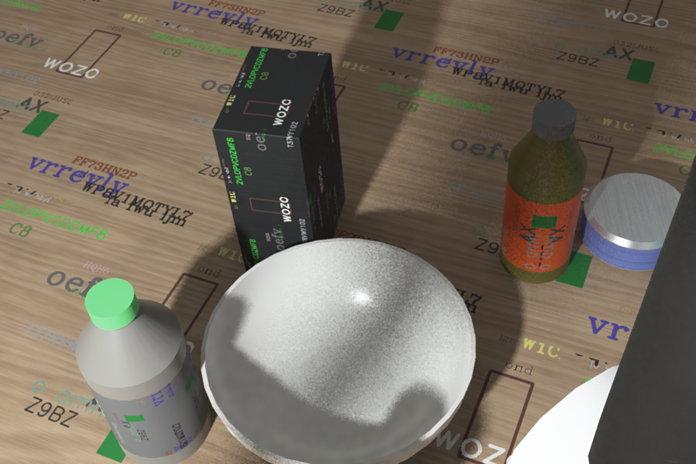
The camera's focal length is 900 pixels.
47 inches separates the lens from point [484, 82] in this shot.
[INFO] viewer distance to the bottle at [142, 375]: 29 inches.
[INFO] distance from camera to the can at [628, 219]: 38 inches.
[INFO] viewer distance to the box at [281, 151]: 33 inches.
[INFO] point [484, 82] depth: 47 inches.
